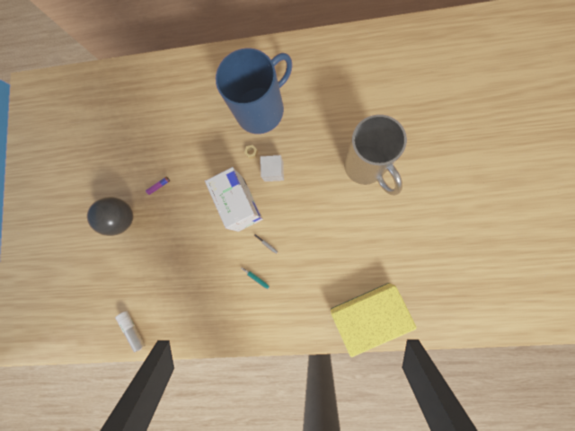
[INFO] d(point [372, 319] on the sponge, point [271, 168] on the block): 270 mm.
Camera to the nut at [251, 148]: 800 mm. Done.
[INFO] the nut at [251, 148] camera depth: 800 mm.
